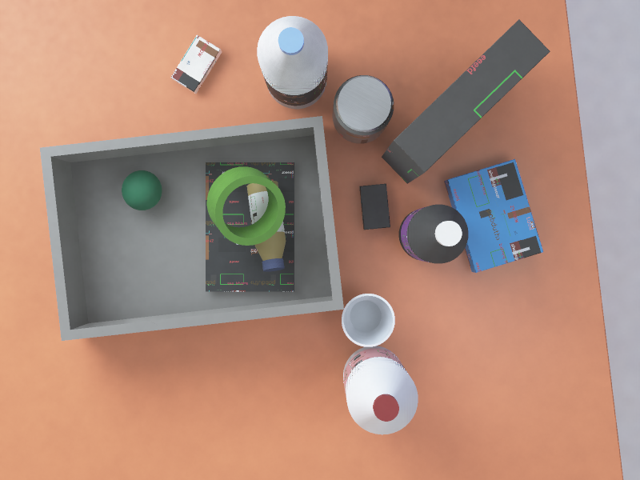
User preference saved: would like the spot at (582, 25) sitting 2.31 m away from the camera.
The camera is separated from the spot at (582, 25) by 2.46 m.
